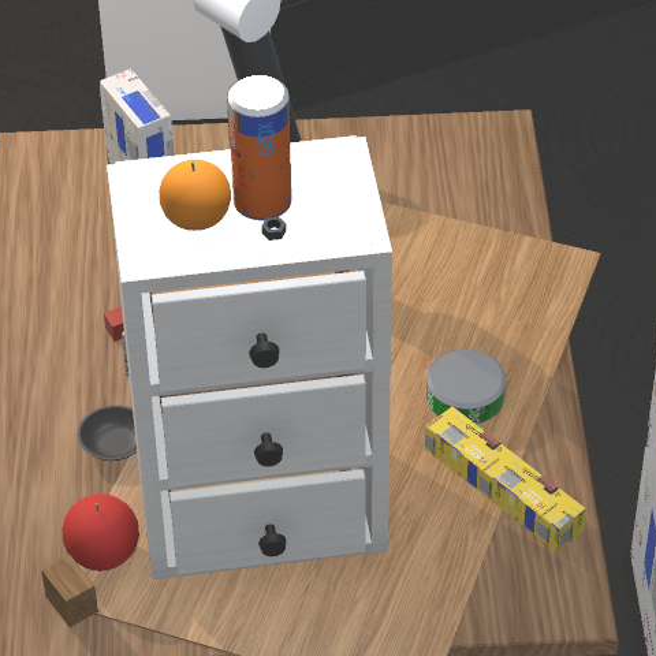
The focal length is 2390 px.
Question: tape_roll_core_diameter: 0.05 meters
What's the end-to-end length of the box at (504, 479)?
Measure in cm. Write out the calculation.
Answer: Depth ≈ 247.0 cm
Edge pixels: (432, 422), (577, 535)
Size in pixels = √((577 - 432)² + (535 - 422)²) = 184 px
Real size = depth × size in pixels / focal length = 247.0 × 184 / 2390 = 19.0 cm
